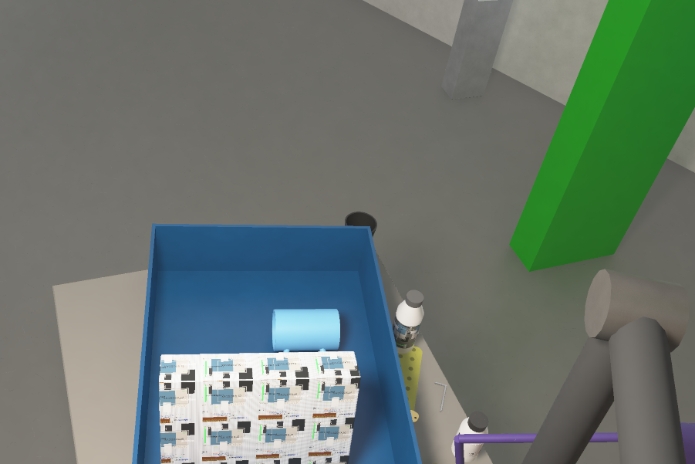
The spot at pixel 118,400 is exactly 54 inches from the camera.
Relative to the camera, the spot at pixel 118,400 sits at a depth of 54 inches.
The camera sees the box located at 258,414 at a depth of 47 inches.
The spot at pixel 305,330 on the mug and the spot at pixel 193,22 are 122 inches apart.
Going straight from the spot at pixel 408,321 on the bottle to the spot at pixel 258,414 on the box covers 16 inches.
